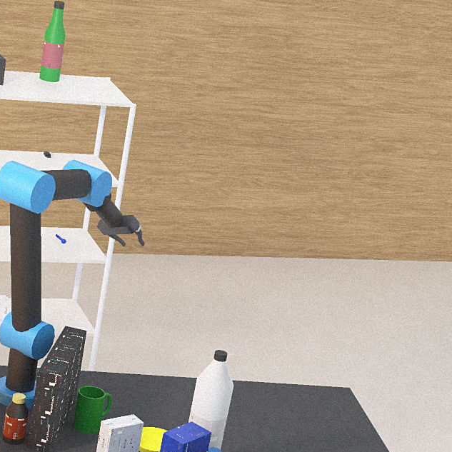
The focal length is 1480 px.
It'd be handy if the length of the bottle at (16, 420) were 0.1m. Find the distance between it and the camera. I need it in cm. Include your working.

Physical size ≈ 12.6 cm
Opposite edges: (12, 444), (19, 393)
Size in the image = sqrt((19 - 12)^2 + (444 - 393)^2) = 51 px
Depth = focal length * physical size / size in the image = 1480 * 12.6 / 51 = 365.6 cm
